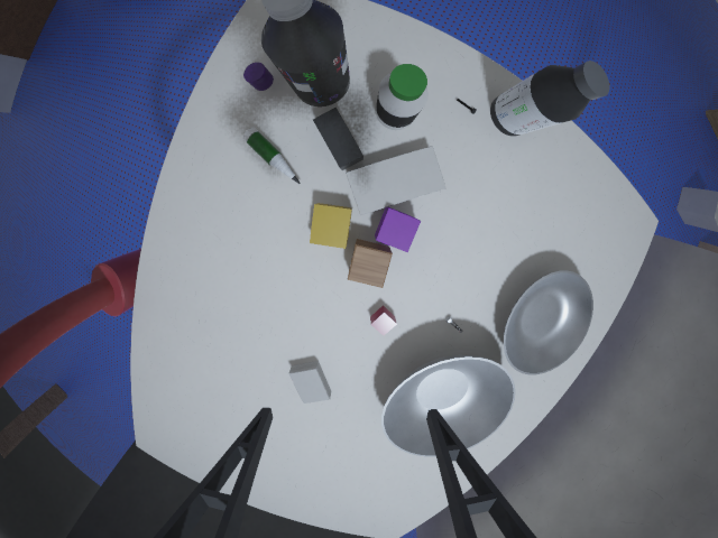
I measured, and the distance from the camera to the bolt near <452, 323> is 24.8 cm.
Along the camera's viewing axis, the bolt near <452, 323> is 24.8 cm out.
